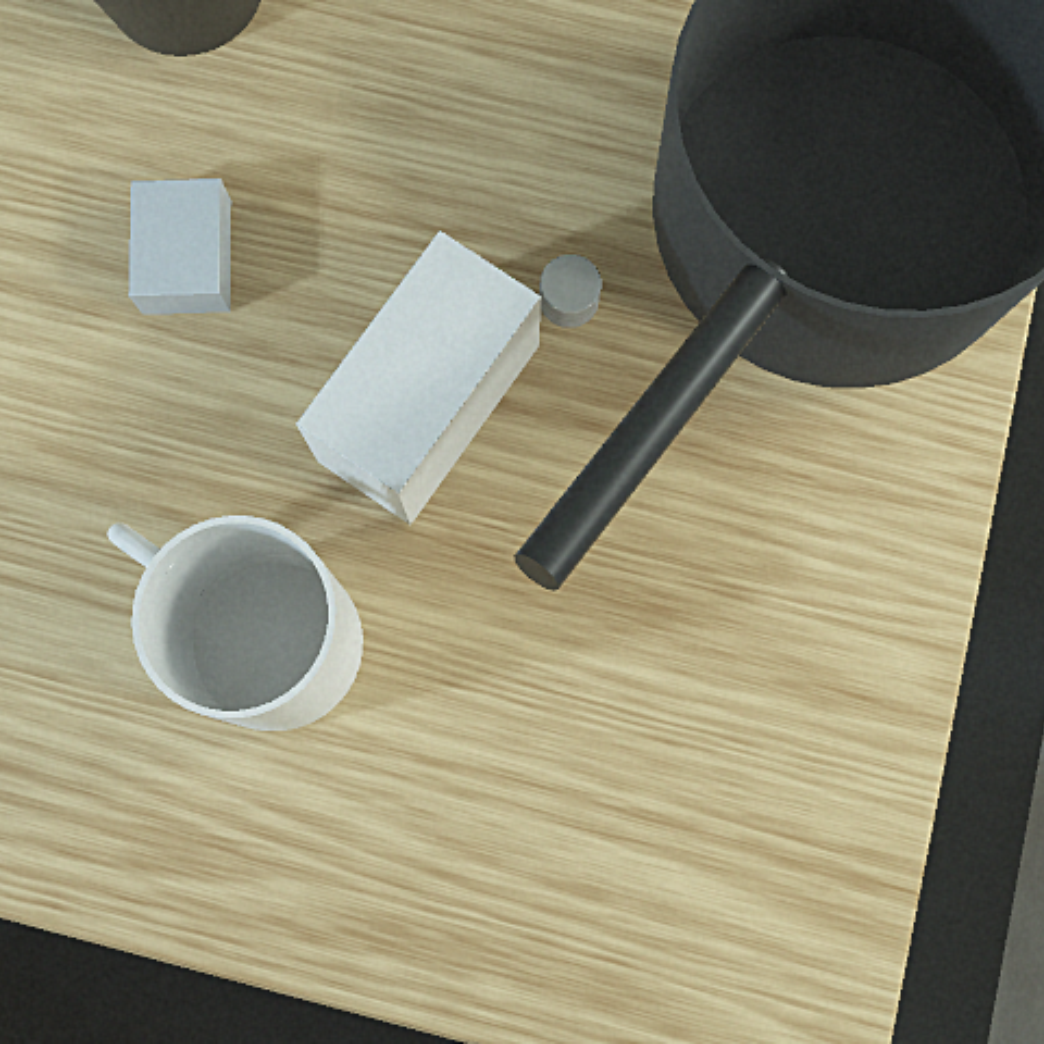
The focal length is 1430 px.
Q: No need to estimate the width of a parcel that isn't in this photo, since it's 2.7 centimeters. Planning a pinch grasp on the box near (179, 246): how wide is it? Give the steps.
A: Distance ≈ 70.4 cm
Edges: (131, 246), (229, 246)
Apparent span = 229 - 131 = 98 px
True span = distance × apparent span / focal length = 70.4 × 98 / 1430 = 4.8 cm
